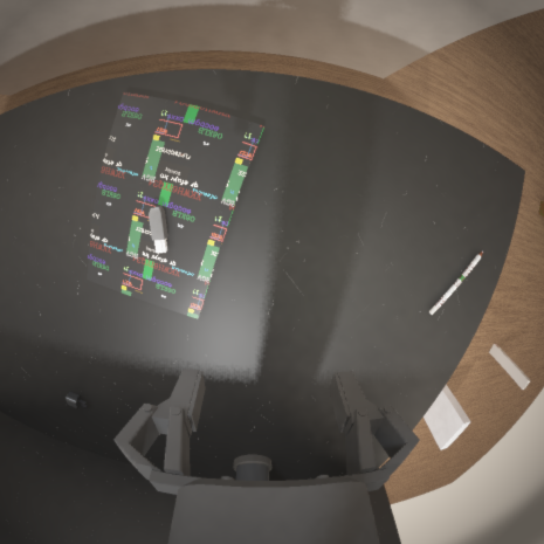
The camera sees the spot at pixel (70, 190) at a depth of 9.6 in.
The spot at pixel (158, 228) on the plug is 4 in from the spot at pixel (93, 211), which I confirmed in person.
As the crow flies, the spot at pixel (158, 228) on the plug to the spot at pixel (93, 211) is 4 in.
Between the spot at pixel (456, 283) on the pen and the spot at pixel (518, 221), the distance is 53.3 in.
